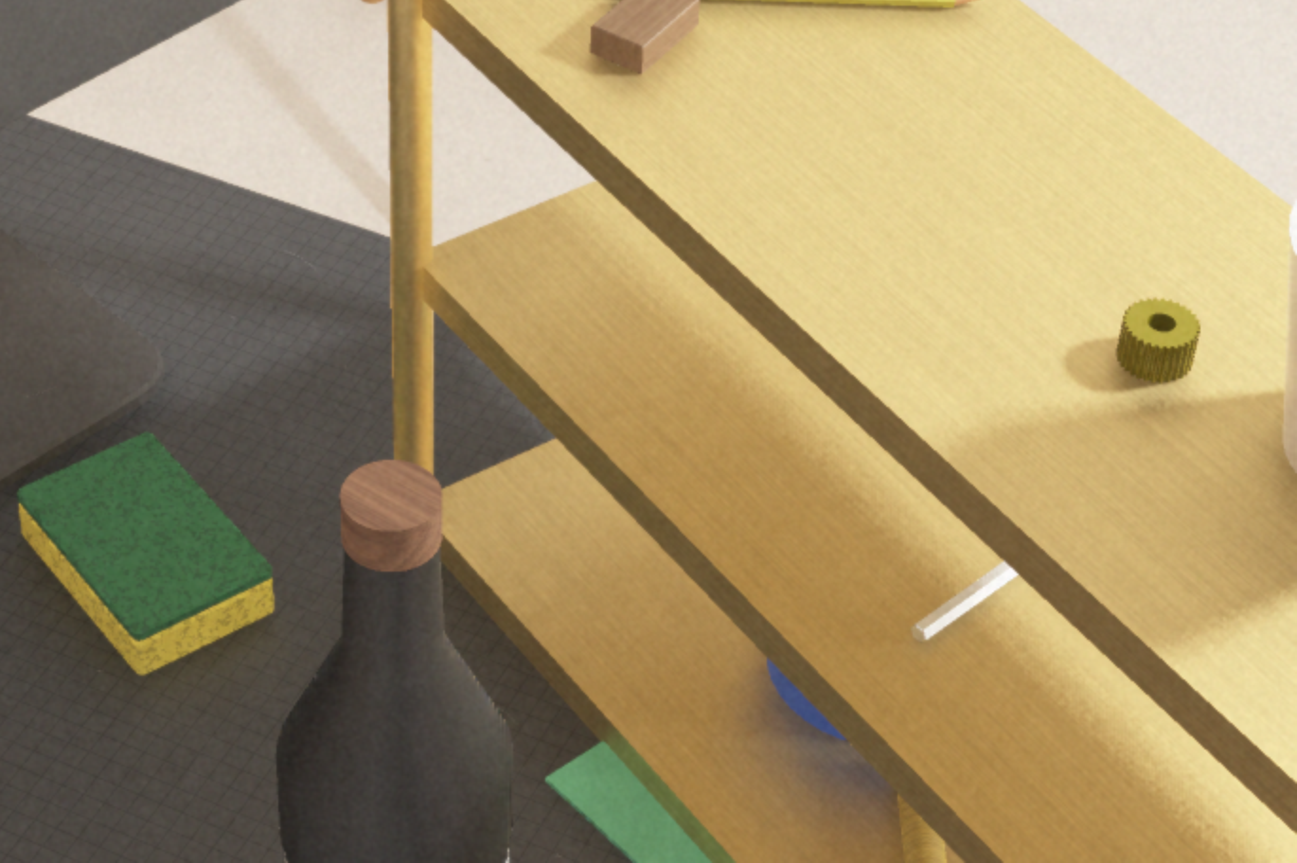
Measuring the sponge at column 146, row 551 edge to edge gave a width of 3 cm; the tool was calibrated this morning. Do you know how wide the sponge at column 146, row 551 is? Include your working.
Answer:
Real span ≈ 3.0 cm (given)
Answer: 3.0 cm
